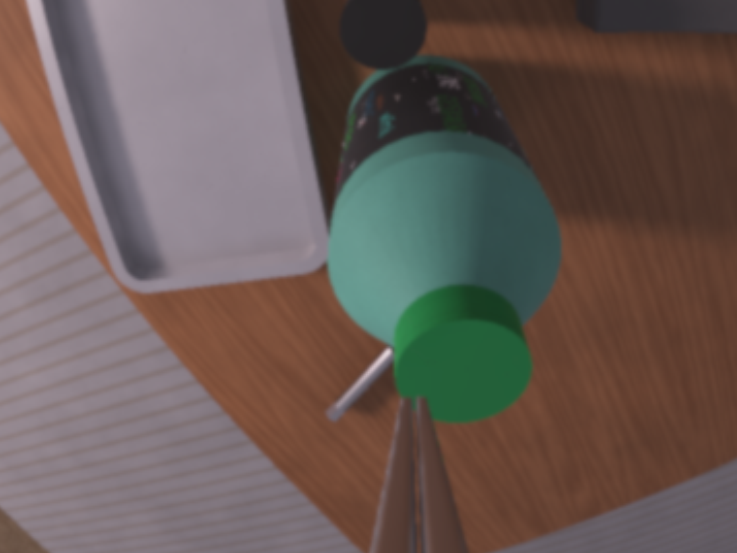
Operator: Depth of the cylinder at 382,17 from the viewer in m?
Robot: around 0.168 metres
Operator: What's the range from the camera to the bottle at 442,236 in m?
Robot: around 0.15 metres
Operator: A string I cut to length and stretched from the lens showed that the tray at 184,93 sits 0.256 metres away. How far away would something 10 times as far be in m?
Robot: 2.56 metres
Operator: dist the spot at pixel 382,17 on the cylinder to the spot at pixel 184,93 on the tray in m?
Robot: around 0.119 metres
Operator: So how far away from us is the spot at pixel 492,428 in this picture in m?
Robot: around 0.362 metres
